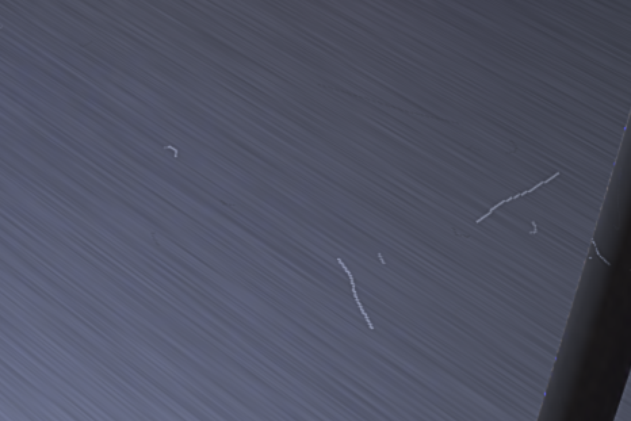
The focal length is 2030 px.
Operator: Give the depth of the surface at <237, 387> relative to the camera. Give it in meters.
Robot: The z-distance from the camera to the surface at <237, 387> is 0.507 metres.
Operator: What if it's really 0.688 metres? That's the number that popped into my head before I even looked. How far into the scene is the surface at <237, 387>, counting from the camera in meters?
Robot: The surface at <237, 387> has a depth from the camera of 0.507 metres.
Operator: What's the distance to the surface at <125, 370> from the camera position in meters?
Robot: The distance from the camera to the surface at <125, 370> is 0.515 metres.
